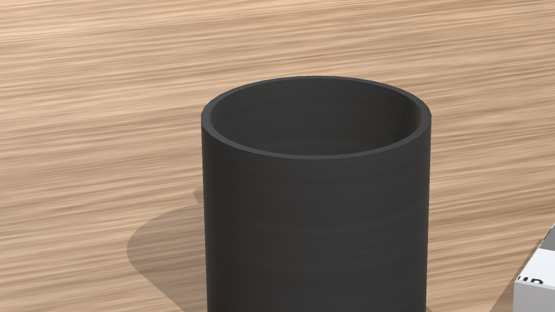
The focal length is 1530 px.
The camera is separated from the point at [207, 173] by 51.9 cm.
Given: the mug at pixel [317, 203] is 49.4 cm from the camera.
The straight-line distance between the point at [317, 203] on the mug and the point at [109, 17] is 41.9 cm.
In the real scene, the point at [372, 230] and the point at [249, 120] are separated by 7.7 cm, point to point.
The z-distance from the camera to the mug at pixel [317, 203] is 49.4 cm.
